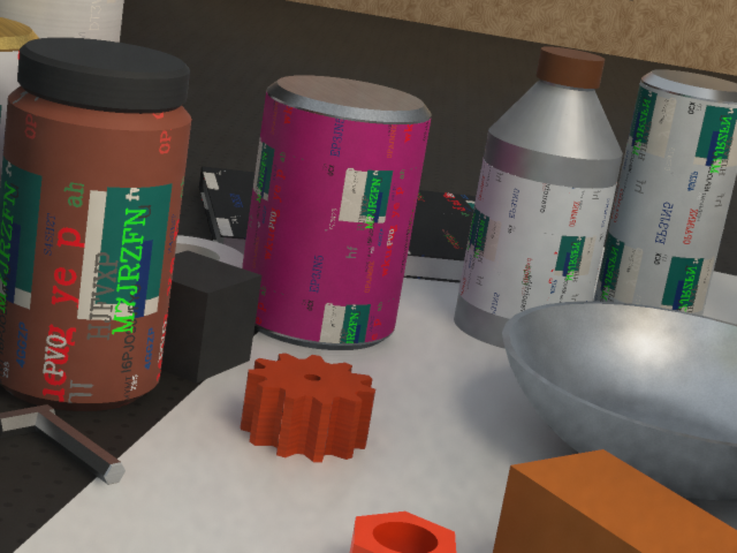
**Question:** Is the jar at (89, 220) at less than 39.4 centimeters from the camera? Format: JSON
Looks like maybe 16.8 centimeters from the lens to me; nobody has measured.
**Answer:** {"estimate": false}

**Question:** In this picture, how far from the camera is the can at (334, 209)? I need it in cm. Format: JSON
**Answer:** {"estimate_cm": 63.5}

